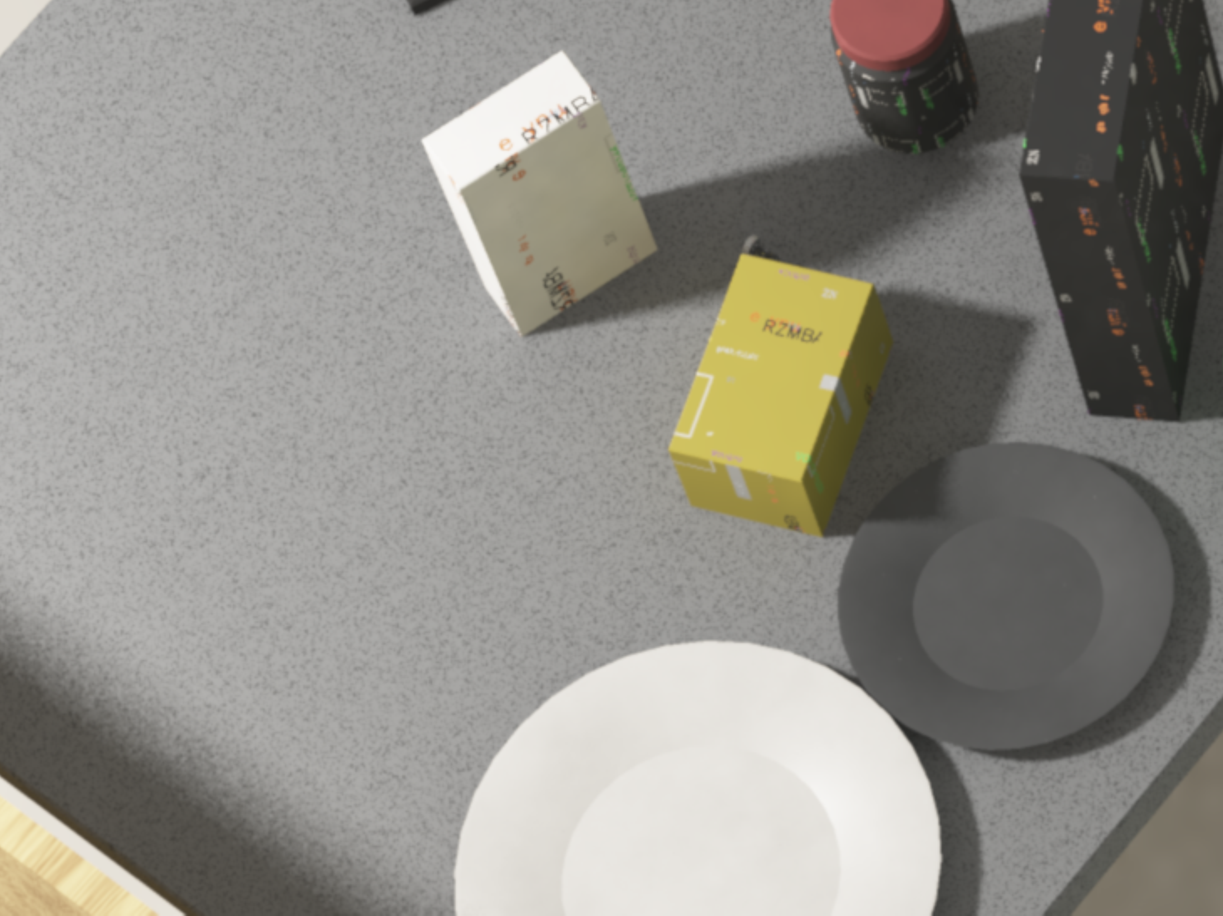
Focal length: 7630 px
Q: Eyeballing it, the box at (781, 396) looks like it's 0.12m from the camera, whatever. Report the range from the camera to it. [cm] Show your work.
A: Real span: about 13.8 cm
Edges: (737, 517), (825, 273)
Apparent span = sqrt((825 - 737)^2 + (517 - 273)^2) = 259 px
Depth = focal length * real span / apparent span = 7630 * 13.8 / 259 = 406.5 cm
